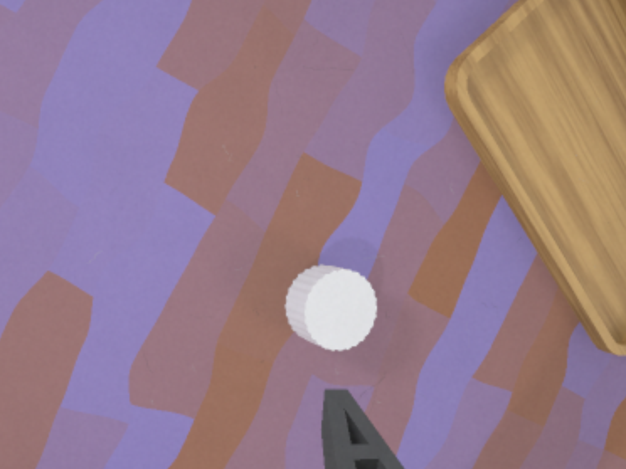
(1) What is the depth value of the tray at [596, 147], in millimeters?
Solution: It's roughly 551 mm from the lens.
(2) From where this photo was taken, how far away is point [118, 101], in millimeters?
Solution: Roughly 395 mm from the viewpoint.
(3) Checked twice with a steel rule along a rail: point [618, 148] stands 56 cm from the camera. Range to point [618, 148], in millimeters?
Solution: Based on your figure, 560 mm.
